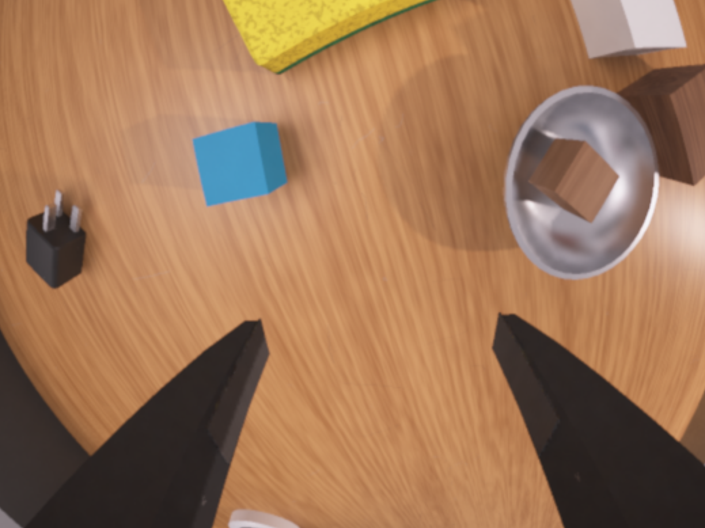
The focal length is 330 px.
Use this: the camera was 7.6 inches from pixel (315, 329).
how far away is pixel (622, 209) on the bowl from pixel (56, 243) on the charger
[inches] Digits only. 13.5
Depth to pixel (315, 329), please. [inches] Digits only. 7.6
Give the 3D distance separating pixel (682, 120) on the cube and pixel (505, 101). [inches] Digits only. 3.6
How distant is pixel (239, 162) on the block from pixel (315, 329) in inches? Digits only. 4.2
